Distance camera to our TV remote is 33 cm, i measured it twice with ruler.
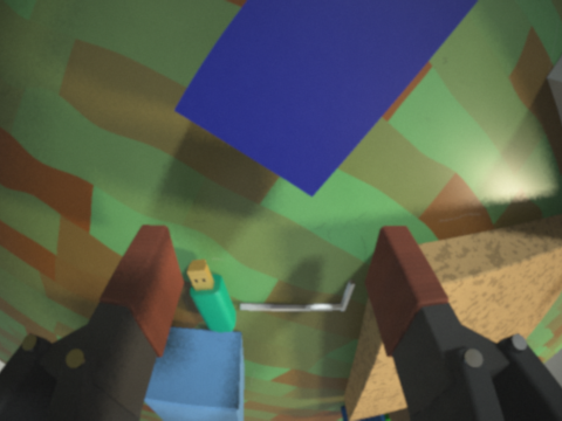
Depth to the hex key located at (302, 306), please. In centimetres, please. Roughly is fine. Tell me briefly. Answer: The camera is 14 cm from the hex key located at (302, 306).
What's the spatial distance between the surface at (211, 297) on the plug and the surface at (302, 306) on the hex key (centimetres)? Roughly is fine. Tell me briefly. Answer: Roughly 5 cm.
